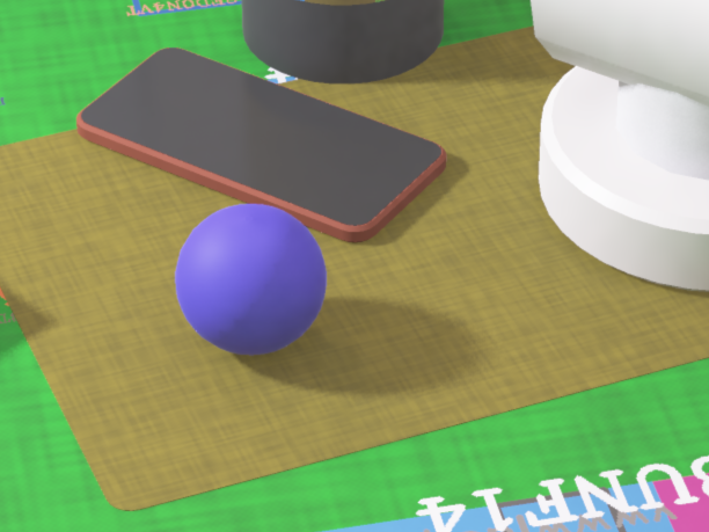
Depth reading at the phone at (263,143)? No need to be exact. 127 centimetres
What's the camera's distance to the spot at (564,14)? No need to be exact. 118 centimetres
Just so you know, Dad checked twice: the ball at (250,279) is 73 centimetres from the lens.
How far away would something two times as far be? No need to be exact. 146 centimetres
